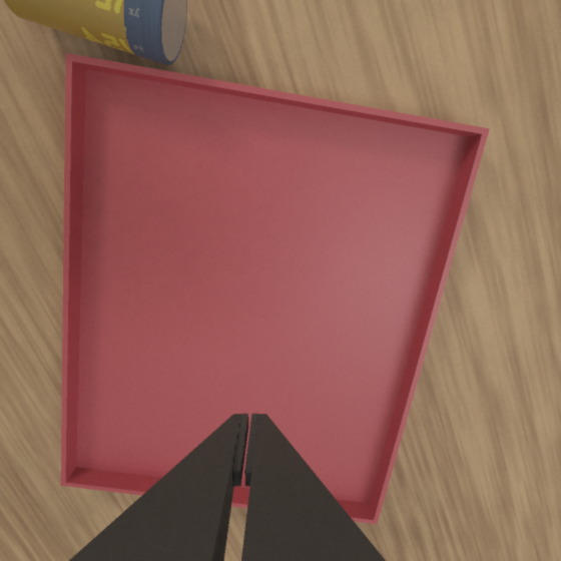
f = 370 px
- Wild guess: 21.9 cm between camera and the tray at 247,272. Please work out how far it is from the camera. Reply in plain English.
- Seen from the camera, the tray at 247,272 lies at a depth of 19.2 cm.
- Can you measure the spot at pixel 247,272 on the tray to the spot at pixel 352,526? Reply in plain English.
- Measured point to point, the spot at pixel 247,272 on the tray and the spot at pixel 352,526 are 13.4 cm apart.
